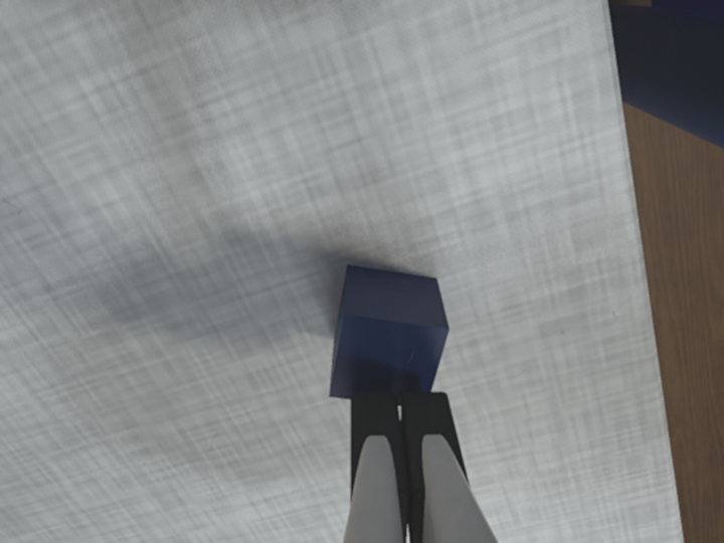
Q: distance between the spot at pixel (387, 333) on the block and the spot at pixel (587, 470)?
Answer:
103 millimeters
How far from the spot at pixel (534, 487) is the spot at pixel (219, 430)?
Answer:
107 millimeters
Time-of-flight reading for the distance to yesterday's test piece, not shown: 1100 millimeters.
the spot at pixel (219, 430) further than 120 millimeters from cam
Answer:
Yes
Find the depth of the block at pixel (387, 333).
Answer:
128 millimeters
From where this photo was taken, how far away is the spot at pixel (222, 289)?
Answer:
151 millimeters
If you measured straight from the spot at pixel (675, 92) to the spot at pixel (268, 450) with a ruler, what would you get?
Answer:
408 millimeters
